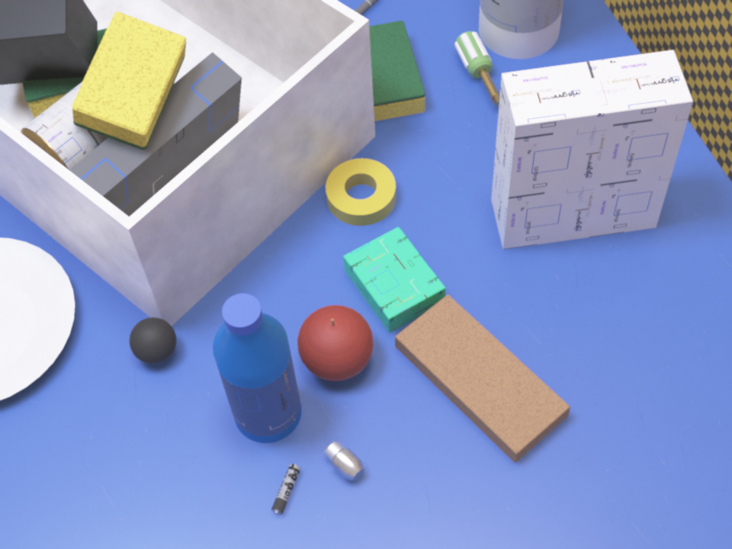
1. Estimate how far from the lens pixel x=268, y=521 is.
101.7 cm
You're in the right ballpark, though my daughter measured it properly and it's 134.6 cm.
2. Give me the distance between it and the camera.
134.6 cm
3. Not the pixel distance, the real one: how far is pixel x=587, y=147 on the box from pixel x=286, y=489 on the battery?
52 cm
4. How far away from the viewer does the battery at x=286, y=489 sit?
135.1 cm
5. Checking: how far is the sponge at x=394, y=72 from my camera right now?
163.8 cm
